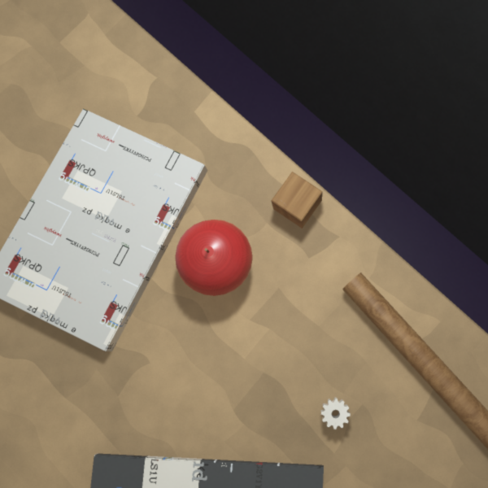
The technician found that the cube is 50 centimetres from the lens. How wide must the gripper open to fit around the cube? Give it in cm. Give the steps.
Distance ≈ 50.0 cm (given)
Endpoints: (280, 188), (313, 211)
Span in the image = √((313 − 280)² + (211 − 188)²) = 40 px
Focal length ≈ 580 px
Physical span = distance × span in the image / focal length = 50.0 × 40 / 580 = 3.4 cm
